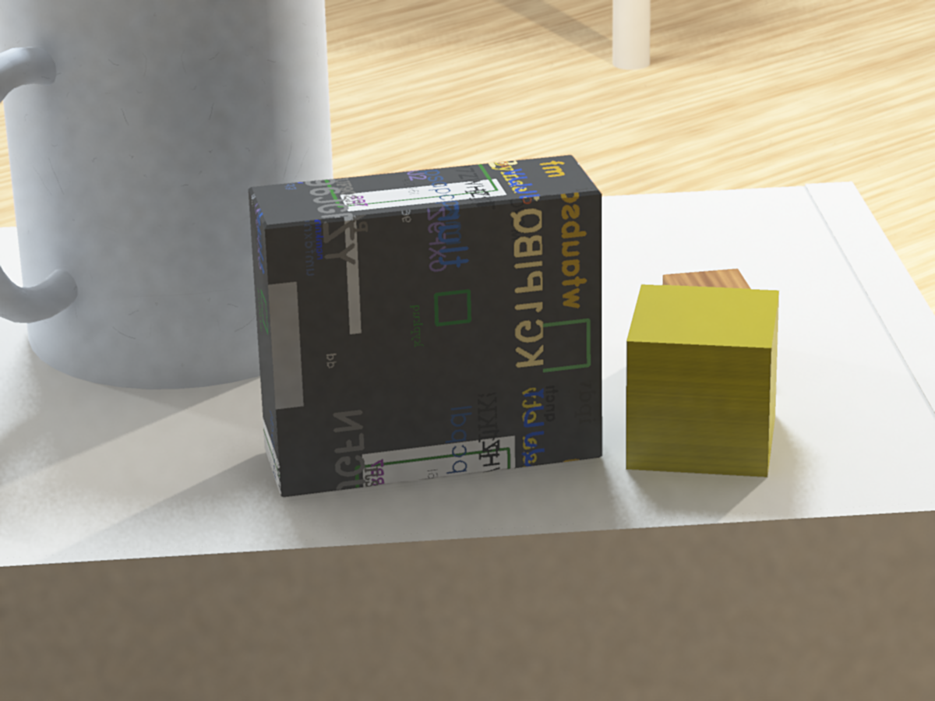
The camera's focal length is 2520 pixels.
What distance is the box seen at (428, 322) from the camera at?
63.2 cm
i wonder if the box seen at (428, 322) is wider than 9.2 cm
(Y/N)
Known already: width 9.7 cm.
Y
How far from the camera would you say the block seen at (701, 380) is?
70.4 cm
